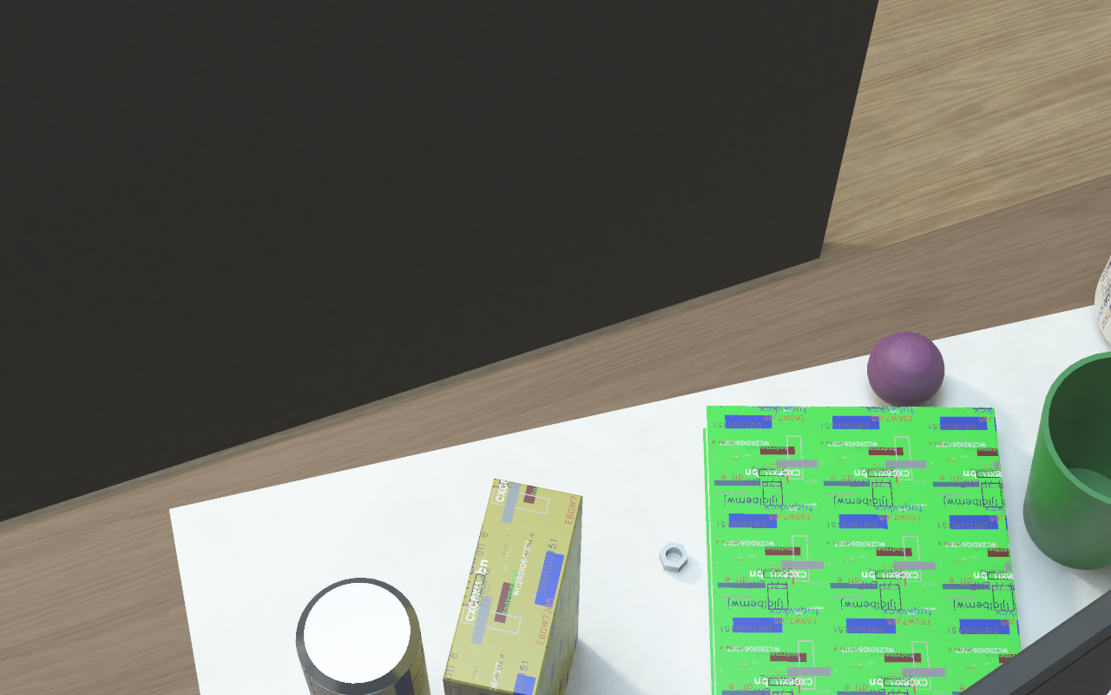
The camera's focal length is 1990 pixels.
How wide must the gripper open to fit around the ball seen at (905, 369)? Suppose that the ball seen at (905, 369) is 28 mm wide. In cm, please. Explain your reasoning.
Physical size ≈ 2.8 cm (given)
Answer: 2.8 cm
